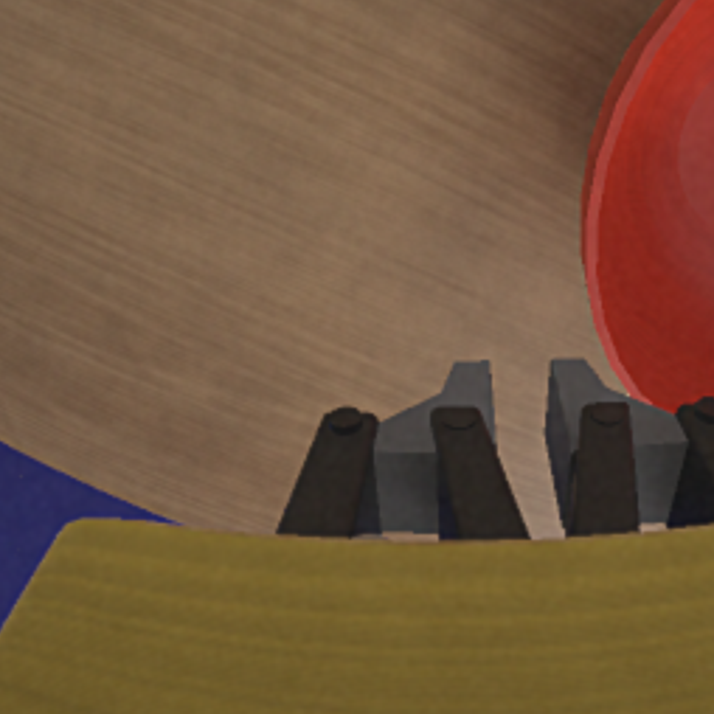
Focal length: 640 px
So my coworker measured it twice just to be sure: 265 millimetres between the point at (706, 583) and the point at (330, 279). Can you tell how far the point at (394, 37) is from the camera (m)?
approx. 0.233m
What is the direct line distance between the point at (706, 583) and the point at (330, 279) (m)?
0.265m
